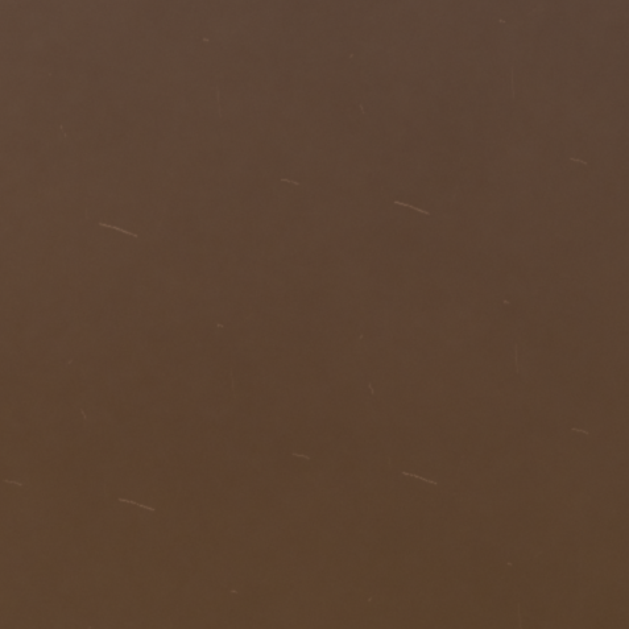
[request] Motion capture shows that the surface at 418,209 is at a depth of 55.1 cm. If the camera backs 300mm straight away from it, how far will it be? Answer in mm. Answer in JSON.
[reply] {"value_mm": 851}
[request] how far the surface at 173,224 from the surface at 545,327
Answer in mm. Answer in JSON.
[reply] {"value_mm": 86}
